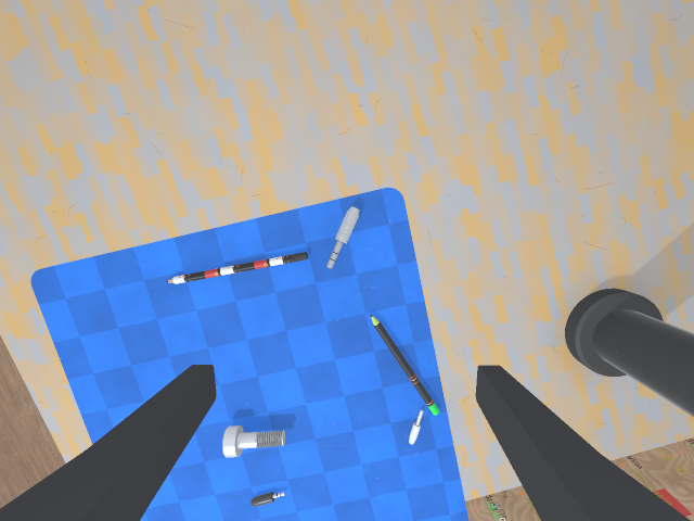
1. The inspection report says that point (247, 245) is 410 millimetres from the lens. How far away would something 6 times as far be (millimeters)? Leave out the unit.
2460
